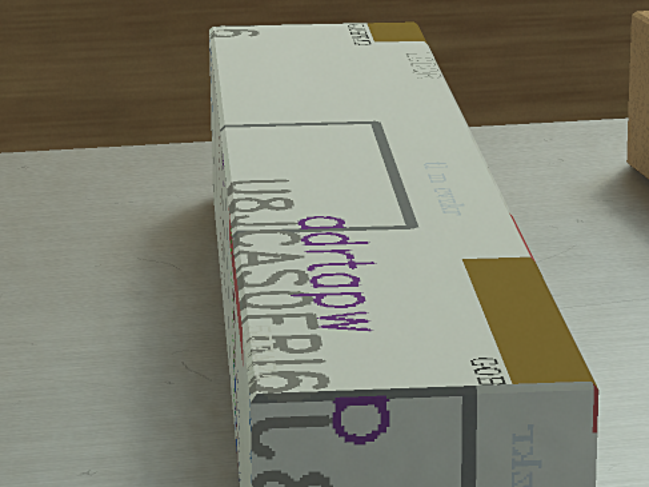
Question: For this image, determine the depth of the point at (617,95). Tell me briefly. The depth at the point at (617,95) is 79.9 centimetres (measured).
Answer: The distance from the camera to the point at (617,95) is 79.9 centimetres.

